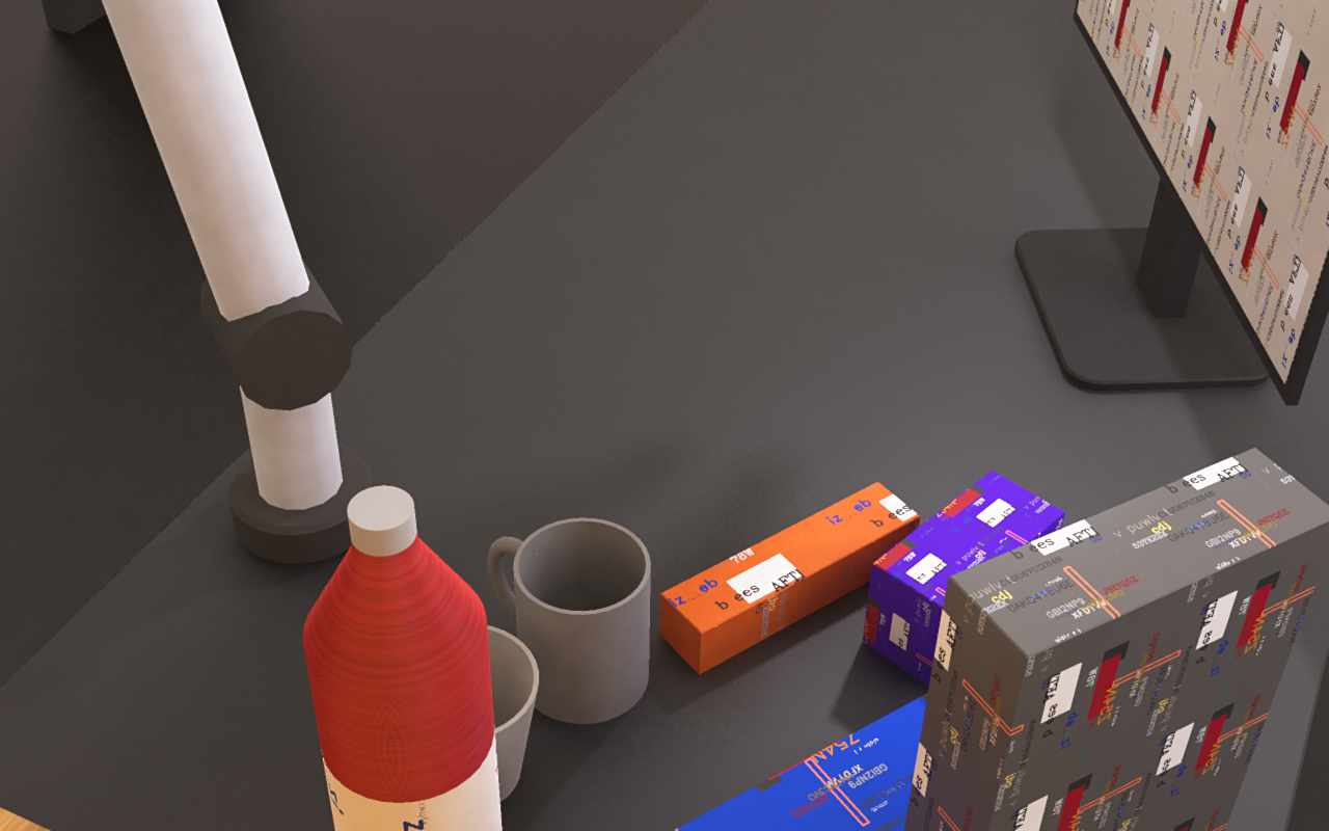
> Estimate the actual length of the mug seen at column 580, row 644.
129 mm
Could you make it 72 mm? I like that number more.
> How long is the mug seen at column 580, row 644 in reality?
129 mm
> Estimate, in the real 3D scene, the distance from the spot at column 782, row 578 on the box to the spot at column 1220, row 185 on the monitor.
441 mm
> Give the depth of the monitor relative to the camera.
1228 mm
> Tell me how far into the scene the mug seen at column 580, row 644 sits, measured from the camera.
1023 mm
